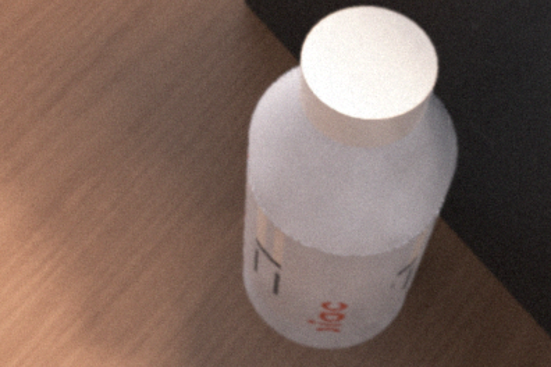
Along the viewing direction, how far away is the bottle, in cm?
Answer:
26 cm
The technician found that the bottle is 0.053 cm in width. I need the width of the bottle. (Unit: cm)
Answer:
It looks closer to 5 cm, so I'd double-check that 0.053 cm.
